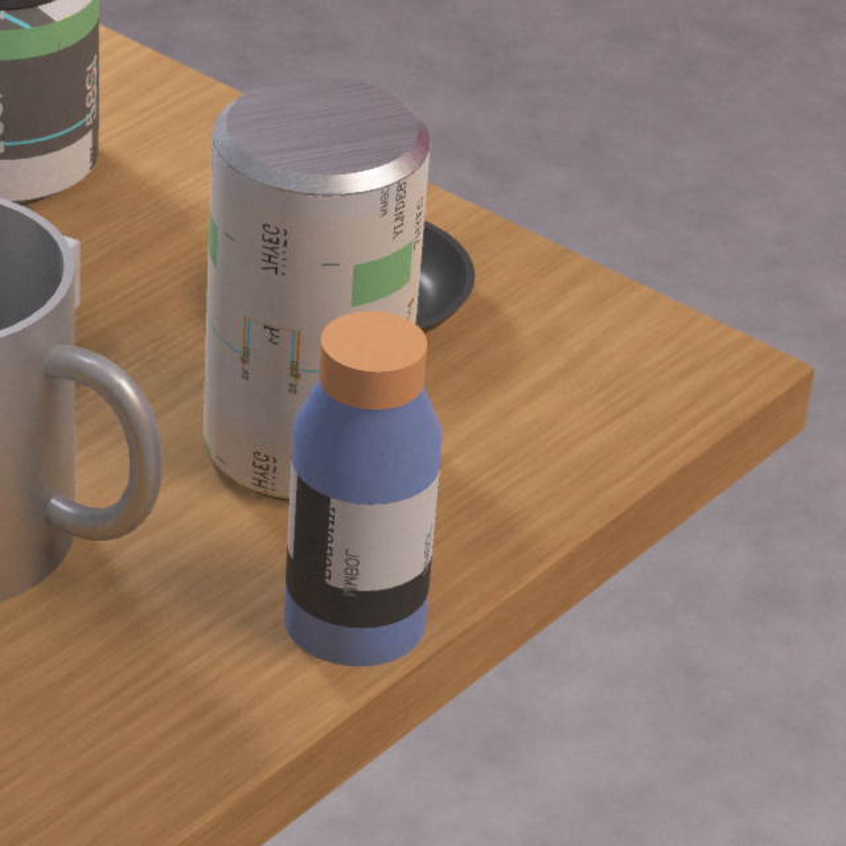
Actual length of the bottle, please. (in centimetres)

10.9

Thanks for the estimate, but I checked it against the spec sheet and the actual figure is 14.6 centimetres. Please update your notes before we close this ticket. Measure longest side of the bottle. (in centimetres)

14.6

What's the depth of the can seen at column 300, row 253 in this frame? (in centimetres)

118.4

